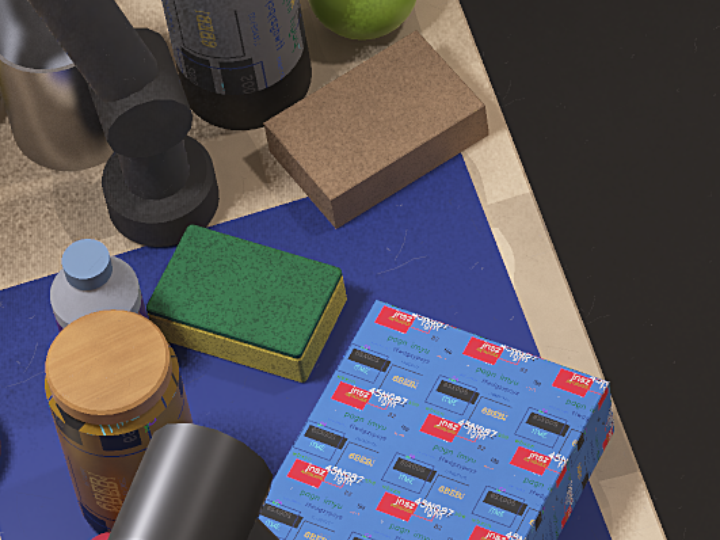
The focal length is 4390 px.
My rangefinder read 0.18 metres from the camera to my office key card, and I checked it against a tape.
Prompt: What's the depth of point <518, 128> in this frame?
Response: About 3.95 metres.

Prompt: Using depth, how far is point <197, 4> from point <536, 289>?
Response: About 0.28 metres.

